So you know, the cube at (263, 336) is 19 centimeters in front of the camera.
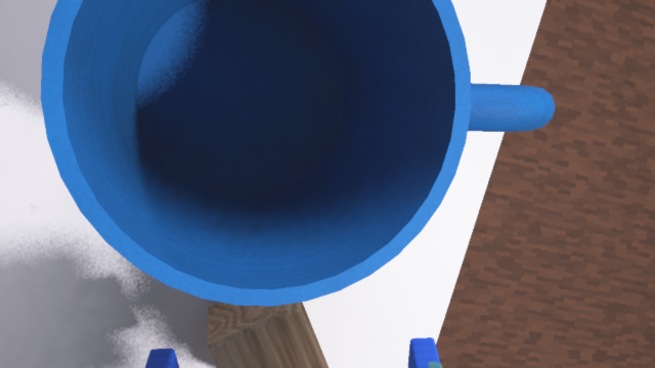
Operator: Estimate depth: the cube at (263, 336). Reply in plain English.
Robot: According to the information above, 19 centimeters.
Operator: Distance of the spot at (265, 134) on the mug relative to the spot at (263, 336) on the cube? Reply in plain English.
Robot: Straight line: 7.9 centimeters.
